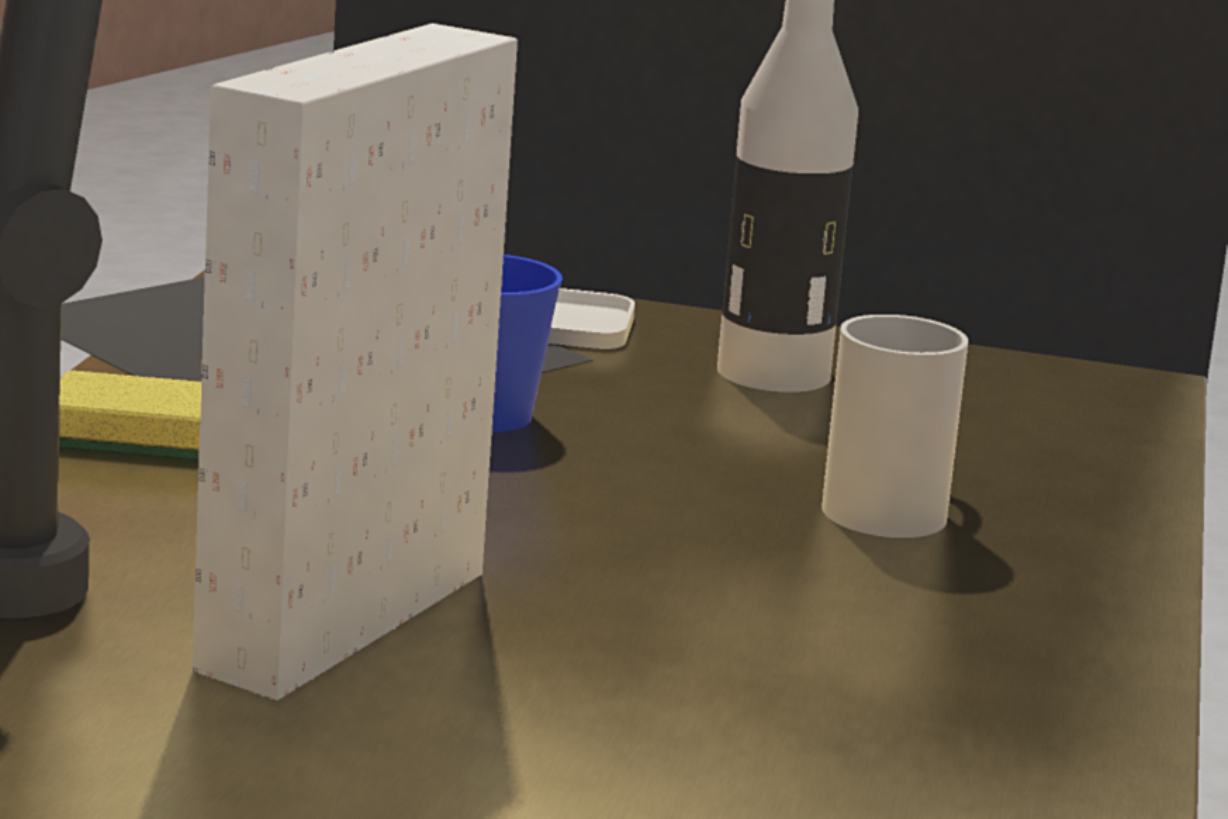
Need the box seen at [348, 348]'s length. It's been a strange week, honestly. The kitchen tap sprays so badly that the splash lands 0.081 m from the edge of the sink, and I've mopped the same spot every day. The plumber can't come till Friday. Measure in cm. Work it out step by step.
Depth ≈ 130.6 cm
Edges: (324, 670), (365, 43)
Span in the image = √((365 − 324)² + (670 − 43)²) = 628 px
Focal length ≈ 2640 px
True span = depth × span in the image / focal length = 130.6 × 628 / 2640 = 31.1 cm
